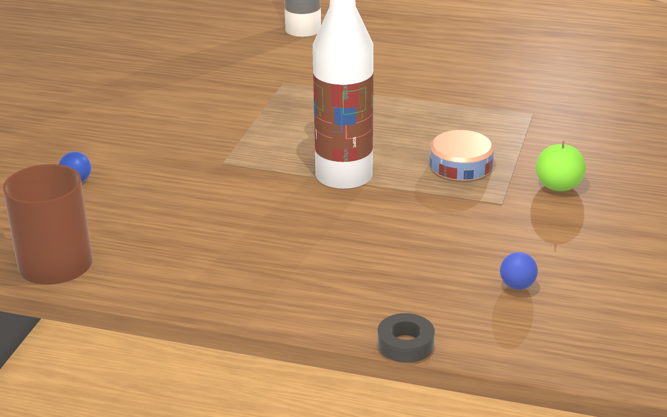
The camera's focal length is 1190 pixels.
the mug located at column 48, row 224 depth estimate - 1.34m
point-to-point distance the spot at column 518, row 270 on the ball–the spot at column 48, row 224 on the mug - 0.53m
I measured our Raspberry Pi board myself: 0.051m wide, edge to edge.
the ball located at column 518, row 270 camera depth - 1.33m
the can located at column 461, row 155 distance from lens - 1.55m
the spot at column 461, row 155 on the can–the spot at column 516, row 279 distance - 0.26m
